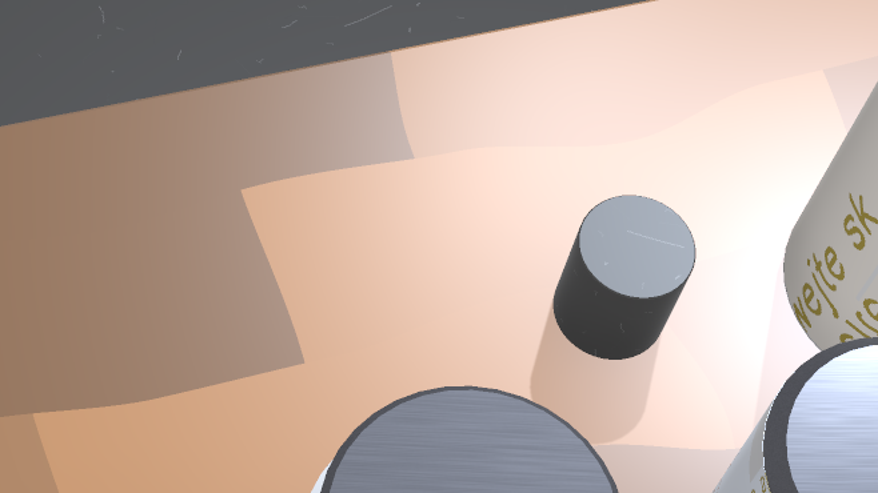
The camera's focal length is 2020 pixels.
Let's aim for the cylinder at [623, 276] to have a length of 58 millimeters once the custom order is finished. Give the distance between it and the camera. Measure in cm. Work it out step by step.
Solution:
Real size ≈ 4.9 cm
Edges: (584, 350), (658, 203)
Size in the image = √((658 − 584)² + (350 − 203)²) = 165 px
Distance = focal length × real size ÷ size in the image = 2020 × 4.9 ÷ 165 = 60.0 cm
